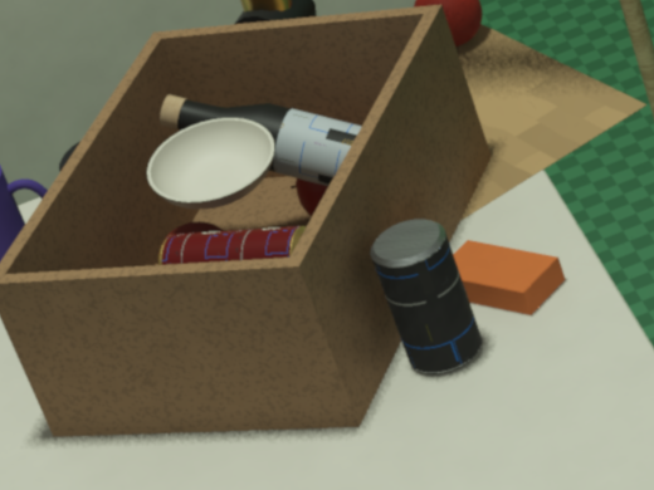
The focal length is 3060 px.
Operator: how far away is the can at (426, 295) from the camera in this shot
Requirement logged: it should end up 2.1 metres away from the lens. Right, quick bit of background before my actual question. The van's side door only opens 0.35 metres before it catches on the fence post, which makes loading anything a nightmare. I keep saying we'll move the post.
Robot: approx. 2.56 metres
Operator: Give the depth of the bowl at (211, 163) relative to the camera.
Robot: approx. 2.76 metres
